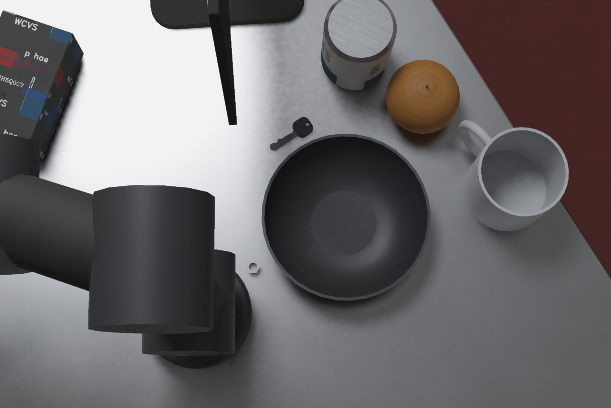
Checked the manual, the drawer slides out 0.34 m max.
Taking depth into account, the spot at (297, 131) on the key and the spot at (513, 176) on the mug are 0.24 m apart.
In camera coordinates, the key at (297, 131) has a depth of 1.31 m.
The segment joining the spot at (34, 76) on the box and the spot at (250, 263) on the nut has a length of 0.3 m.
